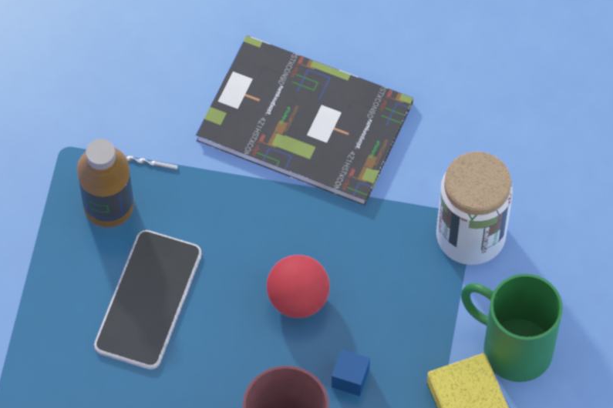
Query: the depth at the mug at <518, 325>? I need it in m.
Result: 2.77 metres.
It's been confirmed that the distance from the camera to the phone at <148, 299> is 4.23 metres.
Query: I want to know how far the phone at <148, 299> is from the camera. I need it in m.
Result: 4.23 metres.
